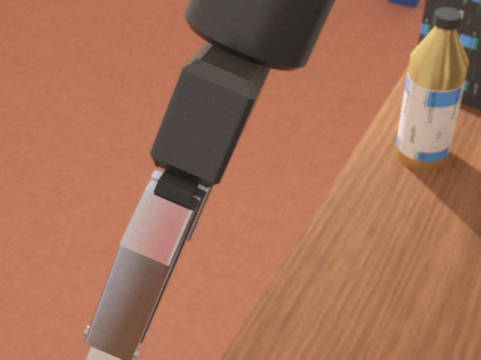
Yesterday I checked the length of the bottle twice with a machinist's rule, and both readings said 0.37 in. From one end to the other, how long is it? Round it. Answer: I think there's been a mix-up: it looks like 8 in, not 0.37 in.
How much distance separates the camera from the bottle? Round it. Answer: Maybe 36 in.
